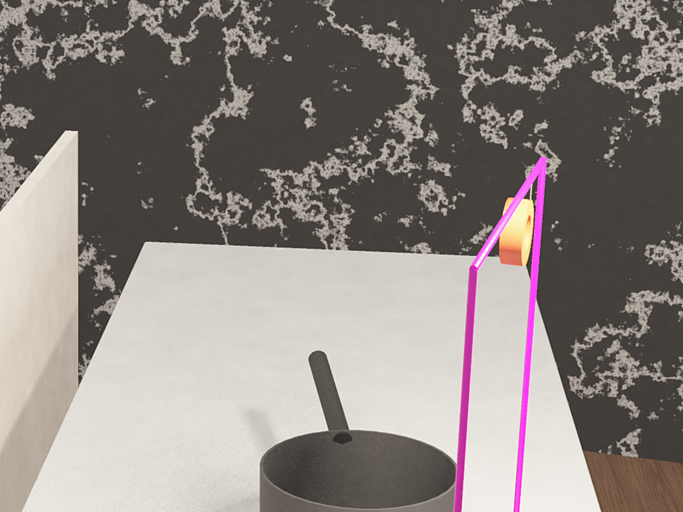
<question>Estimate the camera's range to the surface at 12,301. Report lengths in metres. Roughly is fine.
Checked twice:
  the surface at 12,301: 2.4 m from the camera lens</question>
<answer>2.4 m</answer>
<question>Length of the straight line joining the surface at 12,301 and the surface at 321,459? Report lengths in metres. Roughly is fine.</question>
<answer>approximately 0.7 m</answer>
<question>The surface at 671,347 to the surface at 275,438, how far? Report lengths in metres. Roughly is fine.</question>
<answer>approximately 2.4 m</answer>
